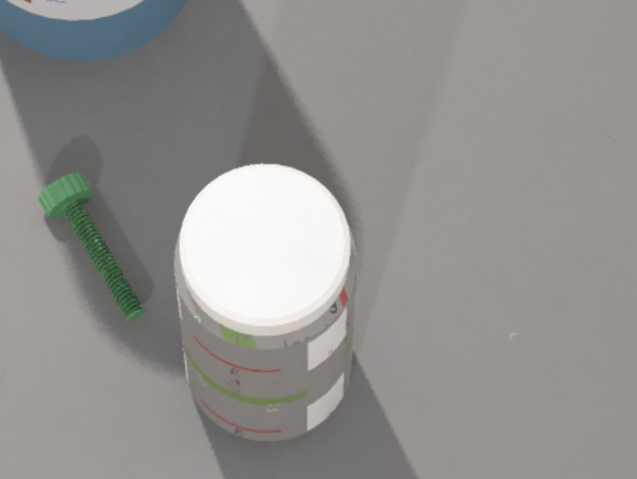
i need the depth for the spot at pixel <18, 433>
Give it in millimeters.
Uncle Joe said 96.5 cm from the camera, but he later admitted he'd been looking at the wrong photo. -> 1224 millimeters
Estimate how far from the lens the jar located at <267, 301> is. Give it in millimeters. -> 1093 millimeters
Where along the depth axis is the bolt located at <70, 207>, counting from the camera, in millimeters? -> 1239 millimeters
